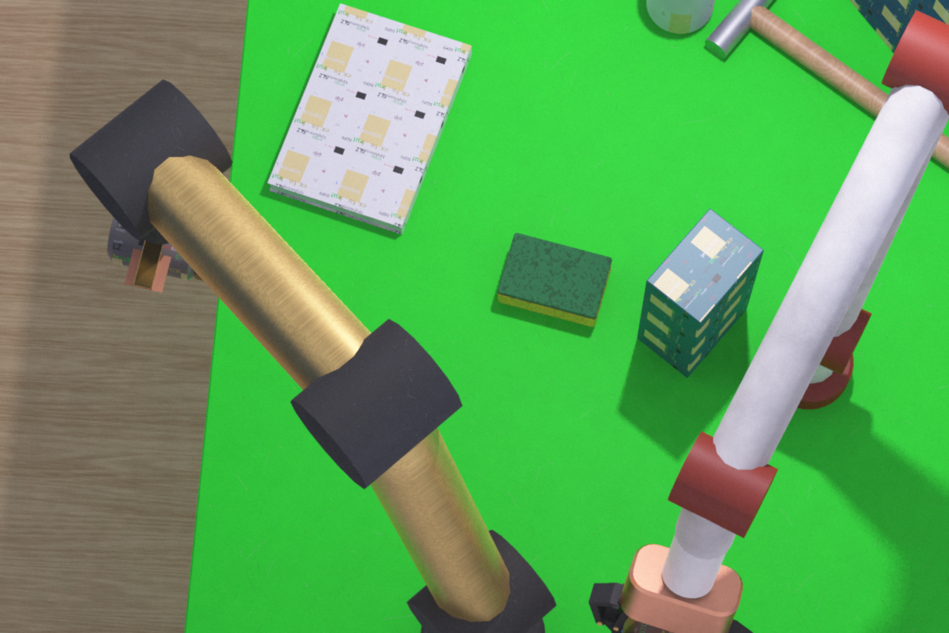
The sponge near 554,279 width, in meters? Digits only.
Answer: 0.07
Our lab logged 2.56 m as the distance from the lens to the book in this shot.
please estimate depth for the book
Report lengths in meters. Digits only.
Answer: 2.56
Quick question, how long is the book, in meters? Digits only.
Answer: 0.21
